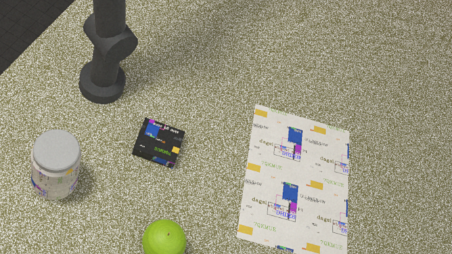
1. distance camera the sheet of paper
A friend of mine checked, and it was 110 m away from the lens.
That 110 m doesn't fit this picture. I'd estimate 109.3 cm.
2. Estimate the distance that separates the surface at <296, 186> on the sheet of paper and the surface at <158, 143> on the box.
Roughly 28.3 cm.
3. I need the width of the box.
8.1 cm
